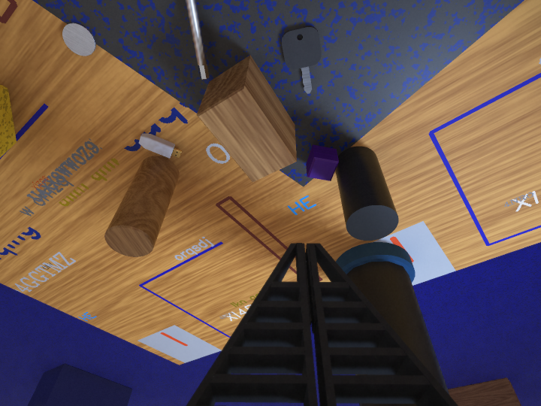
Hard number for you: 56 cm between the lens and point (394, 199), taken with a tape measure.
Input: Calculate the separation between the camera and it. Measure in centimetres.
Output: 56
